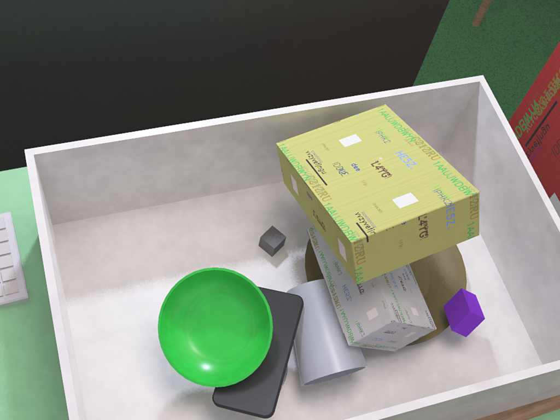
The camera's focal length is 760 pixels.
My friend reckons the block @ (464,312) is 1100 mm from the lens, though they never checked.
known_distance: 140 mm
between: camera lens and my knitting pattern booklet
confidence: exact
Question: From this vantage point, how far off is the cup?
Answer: 894 mm

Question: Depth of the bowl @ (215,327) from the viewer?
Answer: 887 mm

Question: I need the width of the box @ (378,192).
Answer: 173 mm

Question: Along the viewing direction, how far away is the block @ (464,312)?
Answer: 952 mm

